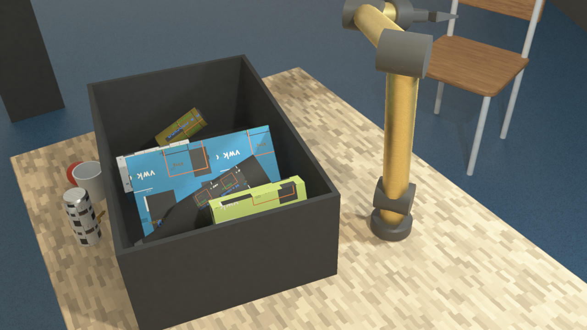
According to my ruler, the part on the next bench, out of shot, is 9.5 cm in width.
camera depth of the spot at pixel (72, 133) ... 293.1 cm.
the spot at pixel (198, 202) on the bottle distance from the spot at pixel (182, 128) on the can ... 32.2 cm.
